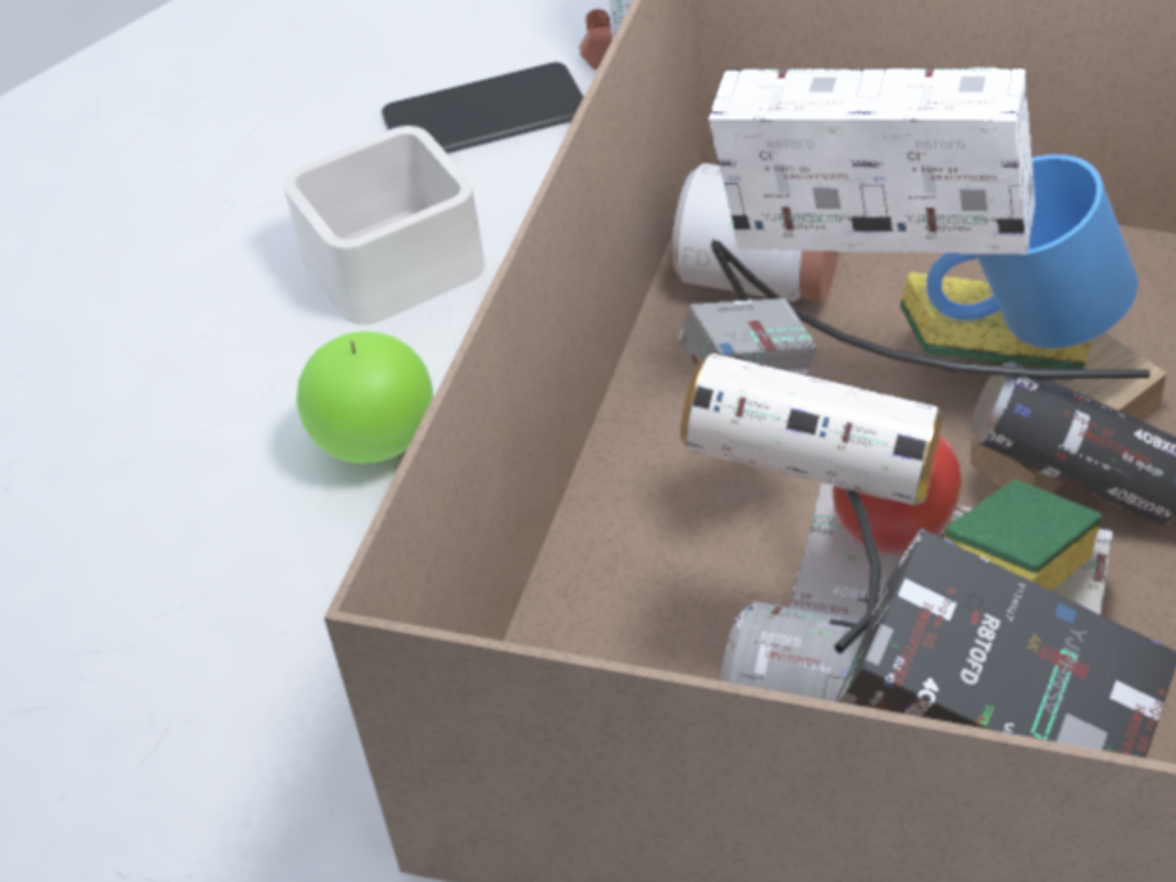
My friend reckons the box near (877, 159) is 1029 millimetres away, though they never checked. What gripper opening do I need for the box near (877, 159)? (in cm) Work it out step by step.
Distance from the camera ~ 112.5 cm
Opposite edges: (871, 70), (871, 251)
Apparent size = 251 - 70 = 181 px
Focal length ~ 1950 px
Physical size = distance from the camera * apparent size / focal length = 112.5 * 181 / 1950 = 10.4 cm
